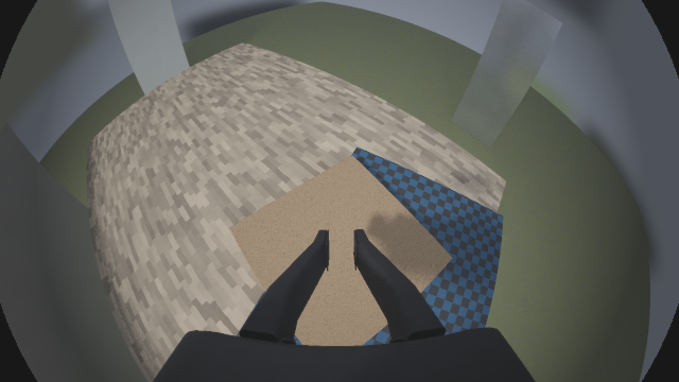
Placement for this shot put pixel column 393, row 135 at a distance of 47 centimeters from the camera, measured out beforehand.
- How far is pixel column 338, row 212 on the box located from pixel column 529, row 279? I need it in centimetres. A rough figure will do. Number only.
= 182
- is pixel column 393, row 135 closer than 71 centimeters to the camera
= yep
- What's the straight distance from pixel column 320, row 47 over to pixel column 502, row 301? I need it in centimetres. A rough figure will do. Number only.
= 367
